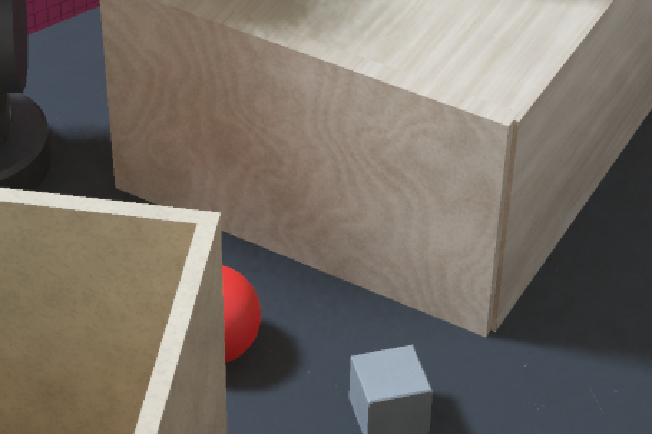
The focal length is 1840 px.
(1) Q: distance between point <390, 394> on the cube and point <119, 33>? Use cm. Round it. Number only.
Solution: 31
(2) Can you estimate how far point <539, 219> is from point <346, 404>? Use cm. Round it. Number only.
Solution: 19
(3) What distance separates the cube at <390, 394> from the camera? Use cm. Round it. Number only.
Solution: 115
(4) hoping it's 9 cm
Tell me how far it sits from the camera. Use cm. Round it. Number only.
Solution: 115
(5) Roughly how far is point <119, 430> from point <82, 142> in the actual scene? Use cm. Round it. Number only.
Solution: 33
